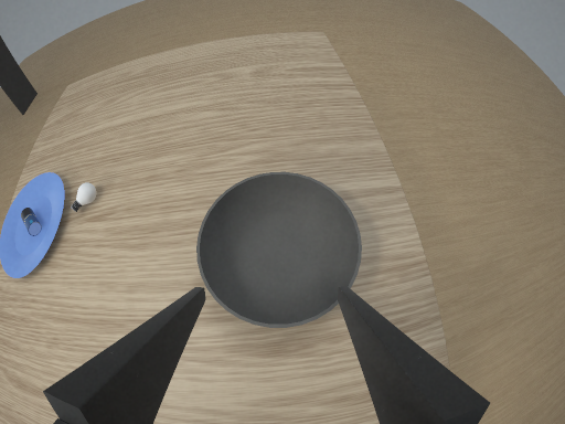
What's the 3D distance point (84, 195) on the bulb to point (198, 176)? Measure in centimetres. 17.2 centimeters
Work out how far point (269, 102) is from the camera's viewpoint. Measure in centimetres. 39 centimeters
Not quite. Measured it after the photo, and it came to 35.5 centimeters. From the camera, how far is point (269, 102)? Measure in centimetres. 35.5 centimeters
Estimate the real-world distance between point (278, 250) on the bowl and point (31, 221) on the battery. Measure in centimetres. 35.1 centimeters
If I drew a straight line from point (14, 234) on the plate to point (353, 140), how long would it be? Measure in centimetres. 54.2 centimeters
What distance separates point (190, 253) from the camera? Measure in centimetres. 25.5 centimeters
